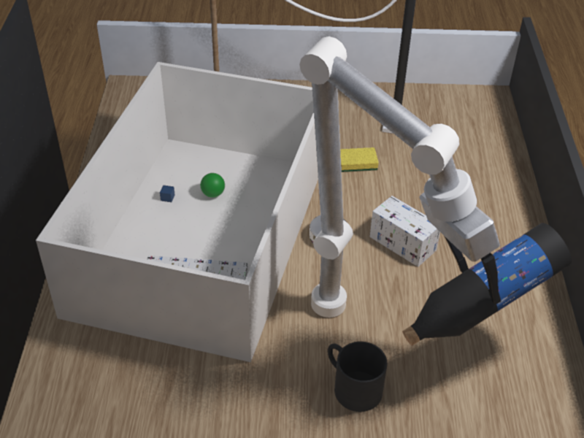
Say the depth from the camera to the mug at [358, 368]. about 1.6 m
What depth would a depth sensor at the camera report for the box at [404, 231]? about 1.8 m
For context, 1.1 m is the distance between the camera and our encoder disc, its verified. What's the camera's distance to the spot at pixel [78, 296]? about 1.6 m
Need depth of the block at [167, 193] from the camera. about 1.9 m
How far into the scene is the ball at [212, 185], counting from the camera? about 1.9 m
